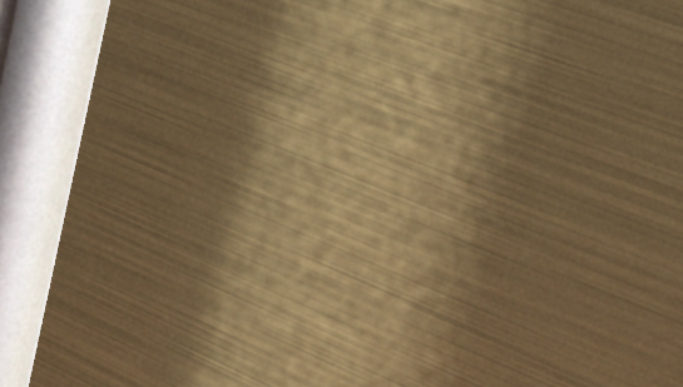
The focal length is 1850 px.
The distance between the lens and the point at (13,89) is 186 mm.
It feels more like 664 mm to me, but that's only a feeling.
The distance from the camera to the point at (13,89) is 186 mm.
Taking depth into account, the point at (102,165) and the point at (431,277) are 47 mm apart.
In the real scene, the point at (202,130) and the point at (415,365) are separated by 38 mm, point to point.
